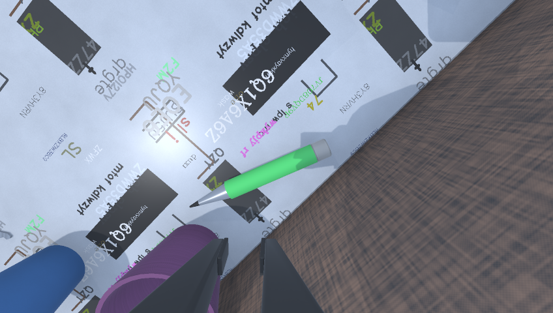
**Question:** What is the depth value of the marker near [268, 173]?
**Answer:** 23.1 centimeters.

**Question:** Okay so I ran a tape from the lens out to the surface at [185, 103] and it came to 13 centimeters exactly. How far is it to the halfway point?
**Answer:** 6.5 centimeters.

